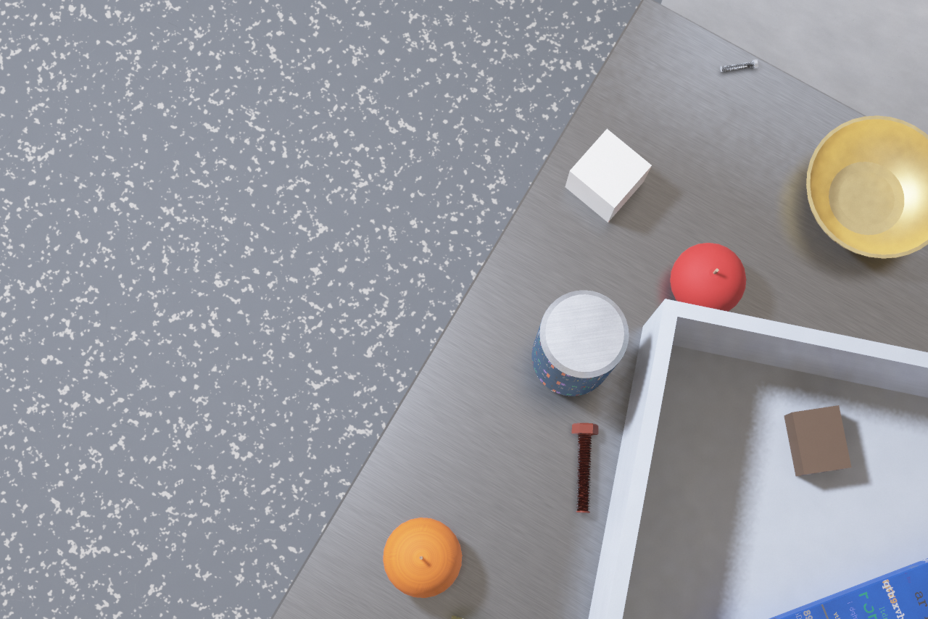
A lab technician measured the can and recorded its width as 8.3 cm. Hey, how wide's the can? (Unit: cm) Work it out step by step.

Actual size = 8.3 cm (as stated)
No estimate is needed, so the answer is 8.3 cm.
